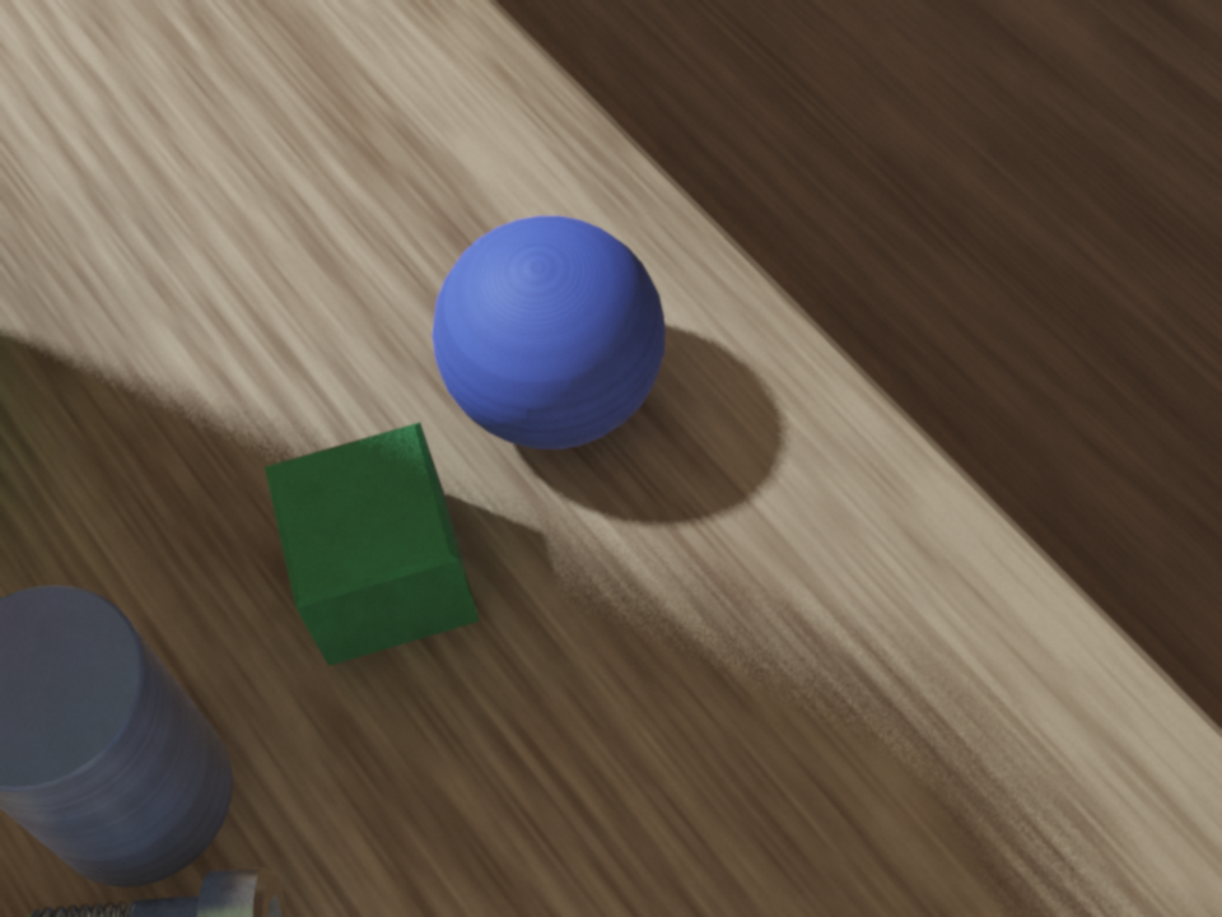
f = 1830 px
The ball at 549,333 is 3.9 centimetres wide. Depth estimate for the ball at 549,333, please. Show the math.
Actual size ≈ 3.9 cm (as stated)
Endpoints: (433, 333), (665, 333)
Size in the image = 665 - 433 = 232 px
Depth = focal length * actual size / size in the image = 1830 * 3.9 / 232 = 30.8 cm
